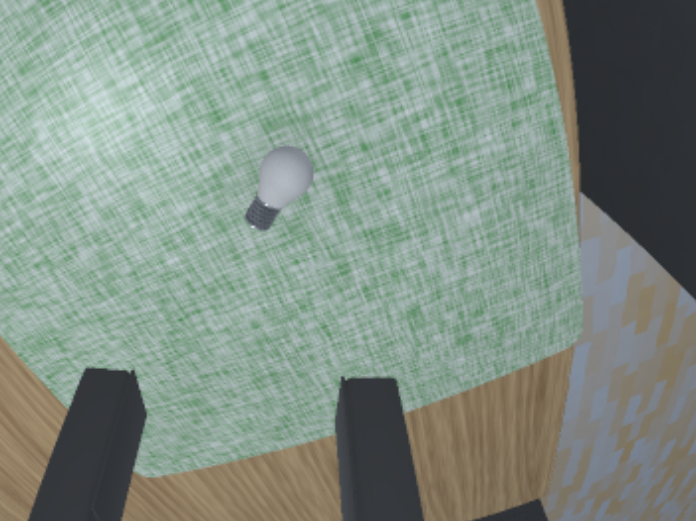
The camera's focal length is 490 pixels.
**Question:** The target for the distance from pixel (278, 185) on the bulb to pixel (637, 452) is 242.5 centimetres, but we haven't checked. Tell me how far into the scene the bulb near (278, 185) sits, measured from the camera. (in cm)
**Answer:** Close to 20.9 cm.

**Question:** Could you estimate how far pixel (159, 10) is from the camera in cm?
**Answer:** It's about 18.1 cm away.

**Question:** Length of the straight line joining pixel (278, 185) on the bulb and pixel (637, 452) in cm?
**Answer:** approx 237.2 cm

